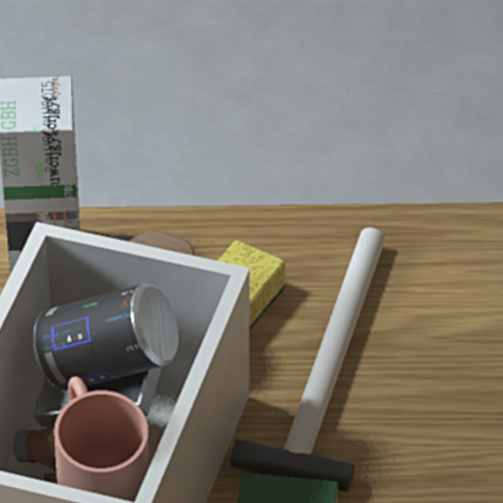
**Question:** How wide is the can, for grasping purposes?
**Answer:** That'd be about 0.07 m.

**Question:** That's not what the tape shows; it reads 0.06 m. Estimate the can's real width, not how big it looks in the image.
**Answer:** 0.06 m wide.

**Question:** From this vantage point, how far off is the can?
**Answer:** The camera is 2.02 m from the can.

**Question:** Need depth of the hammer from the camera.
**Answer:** It's 2.15 m away.

